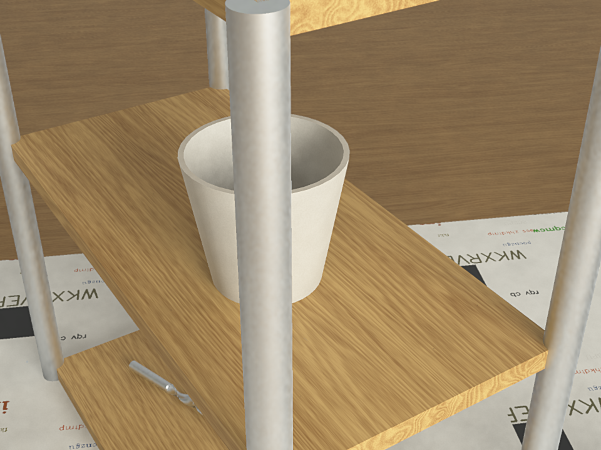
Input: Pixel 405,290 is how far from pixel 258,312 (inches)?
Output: 7.4 inches
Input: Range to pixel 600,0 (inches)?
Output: 145.3 inches
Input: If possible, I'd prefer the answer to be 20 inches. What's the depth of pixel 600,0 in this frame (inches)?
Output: 145.3 inches
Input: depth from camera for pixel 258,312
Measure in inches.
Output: 12.2 inches
